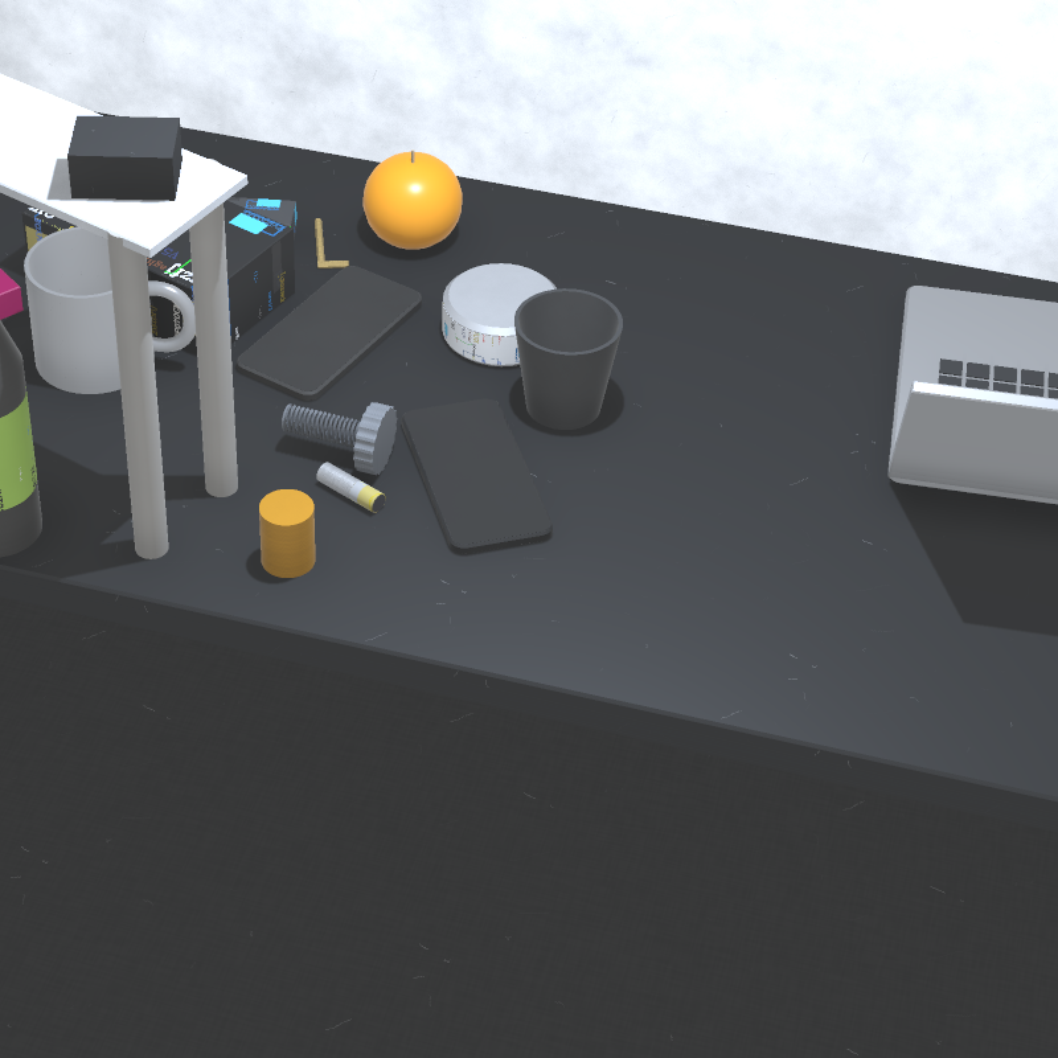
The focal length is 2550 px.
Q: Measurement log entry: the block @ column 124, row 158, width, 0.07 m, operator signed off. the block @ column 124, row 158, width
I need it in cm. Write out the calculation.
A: Physical span ~ 7.0 cm, as given
No estimate is needed, so the answer is 7.0 cm.
